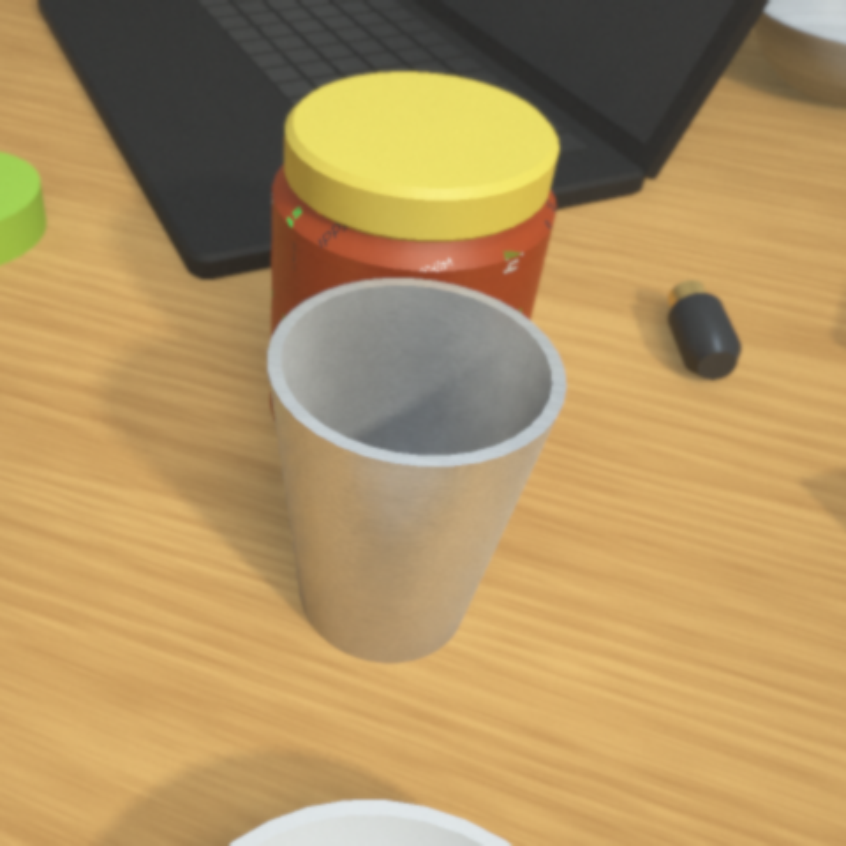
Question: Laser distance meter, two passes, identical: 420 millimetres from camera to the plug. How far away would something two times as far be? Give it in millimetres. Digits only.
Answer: 840

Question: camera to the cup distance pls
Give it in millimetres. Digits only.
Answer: 321

